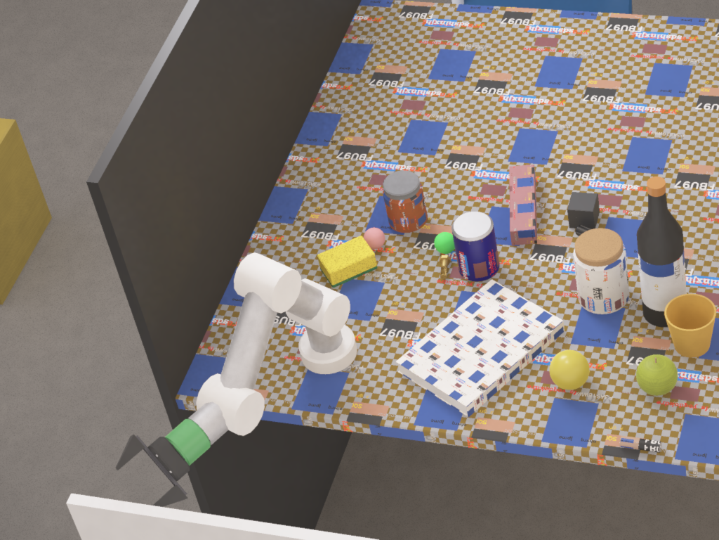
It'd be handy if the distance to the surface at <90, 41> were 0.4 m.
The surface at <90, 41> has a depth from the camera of 5.5 m.
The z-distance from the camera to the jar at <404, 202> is 3.5 m.
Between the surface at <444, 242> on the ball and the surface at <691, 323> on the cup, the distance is 0.5 m.
